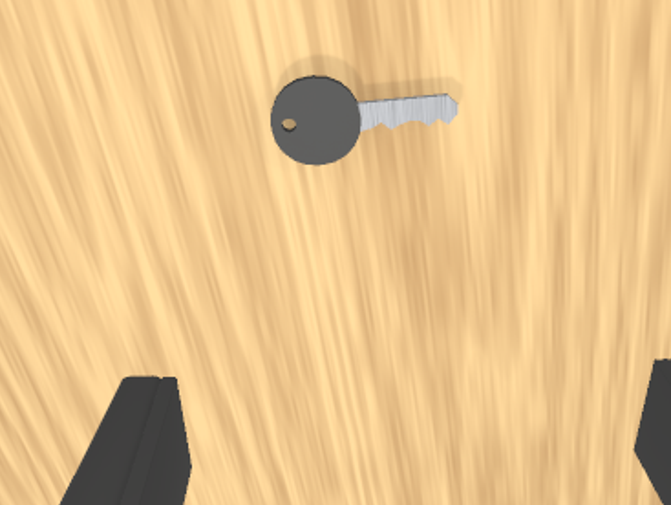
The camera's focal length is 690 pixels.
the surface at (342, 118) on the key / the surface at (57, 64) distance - 8 centimetres
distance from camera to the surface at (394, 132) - 20 centimetres
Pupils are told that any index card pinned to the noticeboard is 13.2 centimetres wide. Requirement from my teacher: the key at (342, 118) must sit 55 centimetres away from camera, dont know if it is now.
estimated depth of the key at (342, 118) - 19.4 centimetres
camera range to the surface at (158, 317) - 22.9 centimetres
